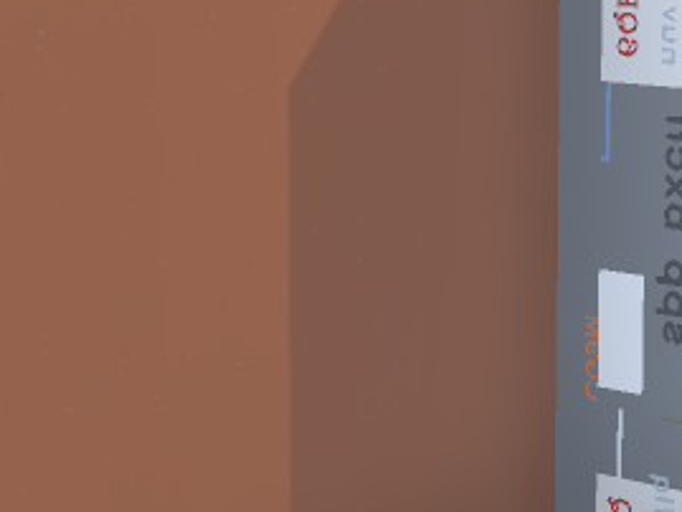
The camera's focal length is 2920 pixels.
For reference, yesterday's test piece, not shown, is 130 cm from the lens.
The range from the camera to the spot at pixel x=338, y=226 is 56 cm.
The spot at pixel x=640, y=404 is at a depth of 65 cm.
